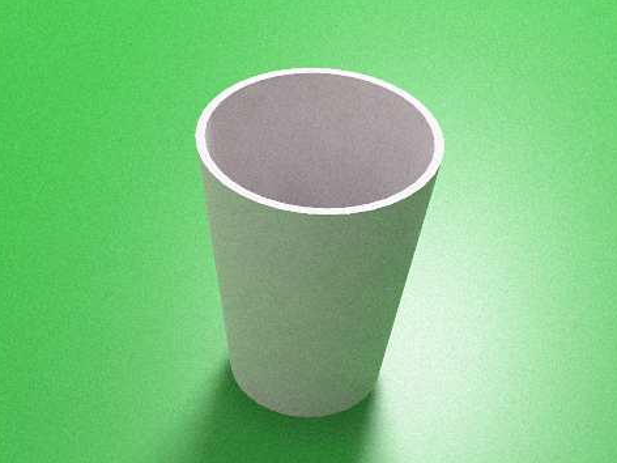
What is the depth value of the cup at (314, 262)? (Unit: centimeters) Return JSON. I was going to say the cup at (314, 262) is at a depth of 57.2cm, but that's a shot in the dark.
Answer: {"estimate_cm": 40.7}
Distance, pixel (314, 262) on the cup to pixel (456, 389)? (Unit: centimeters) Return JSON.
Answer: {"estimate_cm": 10.6}
